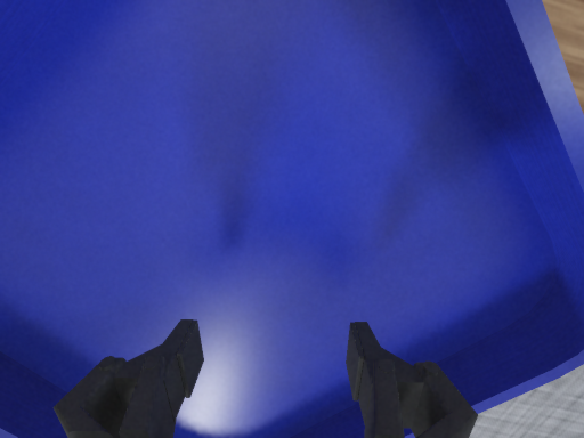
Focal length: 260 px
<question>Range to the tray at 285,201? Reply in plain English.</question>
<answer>The distance from the camera to the tray at 285,201 is 4.7 inches.</answer>
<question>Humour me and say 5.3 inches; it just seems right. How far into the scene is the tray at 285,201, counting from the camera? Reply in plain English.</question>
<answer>Measured from the camera, the tray at 285,201 is 4.7 inches away.</answer>
